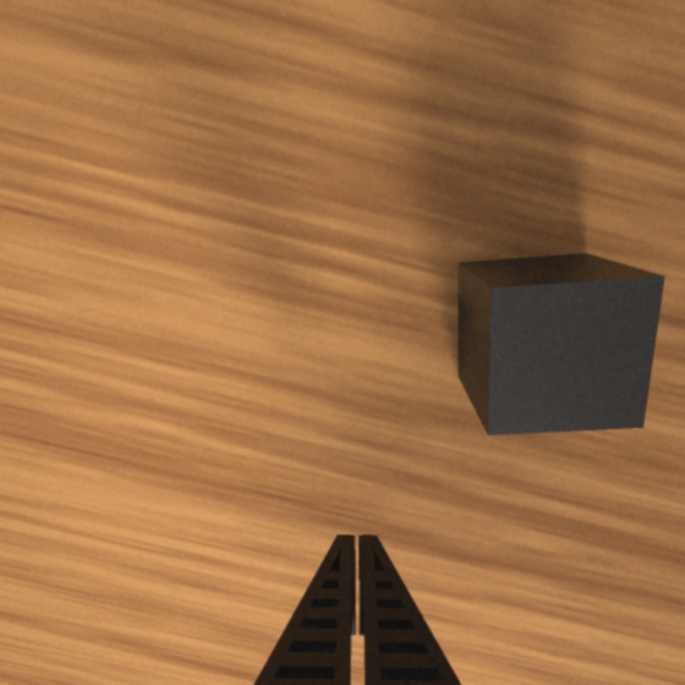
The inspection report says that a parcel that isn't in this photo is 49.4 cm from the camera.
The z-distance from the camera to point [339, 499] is 14.2 cm.
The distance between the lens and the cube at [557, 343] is 9 cm.
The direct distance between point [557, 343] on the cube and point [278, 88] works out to 8.3 cm.
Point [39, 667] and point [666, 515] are 22.1 cm apart.
